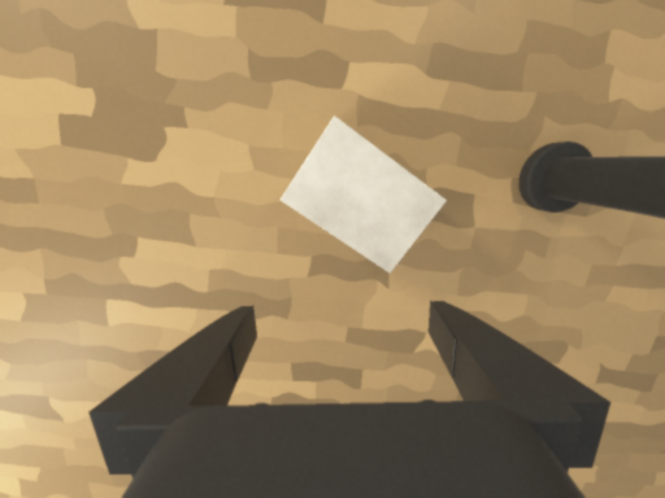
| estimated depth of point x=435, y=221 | 17in. |
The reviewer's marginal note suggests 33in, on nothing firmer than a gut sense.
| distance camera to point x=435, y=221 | 17in. |
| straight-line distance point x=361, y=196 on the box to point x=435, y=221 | 6in. |
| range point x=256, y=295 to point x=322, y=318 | 4in. |
